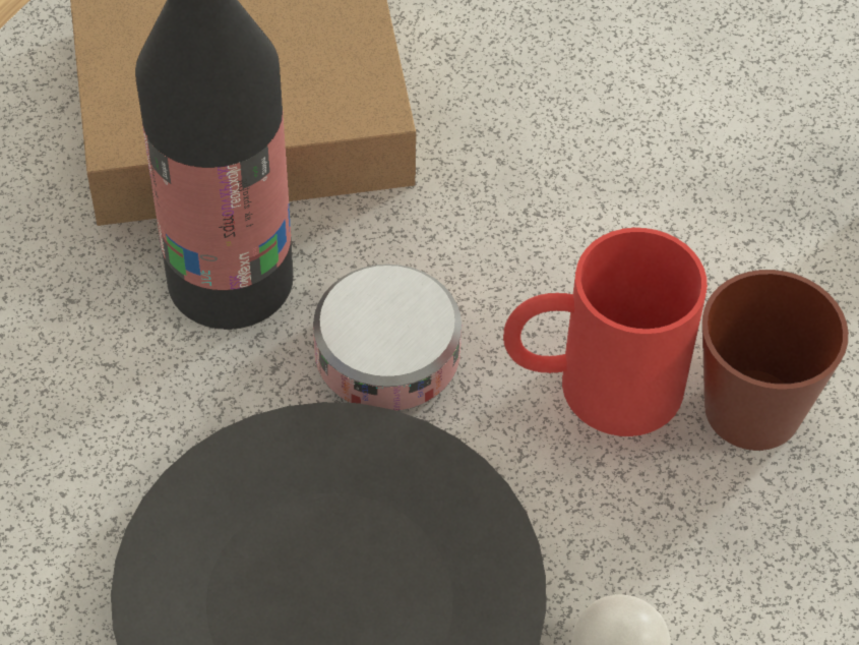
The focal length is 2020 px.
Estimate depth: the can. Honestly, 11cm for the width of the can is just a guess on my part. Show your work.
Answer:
Actual size ≈ 8.3 cm
Edge pixels: (314, 337), (461, 337)
Size in the image = 461 - 314 = 147 px
Distance from the camera = focal length × actual size / size in the image = 2020 × 8.3 / 147 = 114.1 cm
